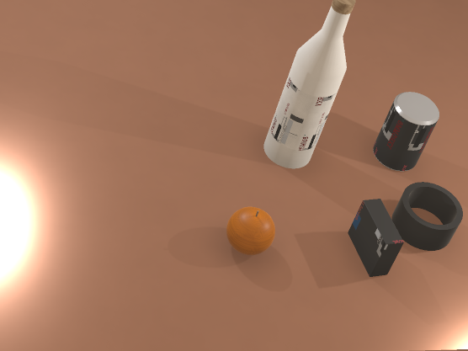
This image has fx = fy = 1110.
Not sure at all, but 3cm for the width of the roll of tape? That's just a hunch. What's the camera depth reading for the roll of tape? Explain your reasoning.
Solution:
True span ≈ 9.2 cm
Edge pixels: (398, 202), (455, 230)
Span in the image = √((455 - 398)² + (230 - 202)²) = 64 px
Distance from the camera = focal length × true span / span in the image = 1110 × 9.2 / 64 = 159.6 cm
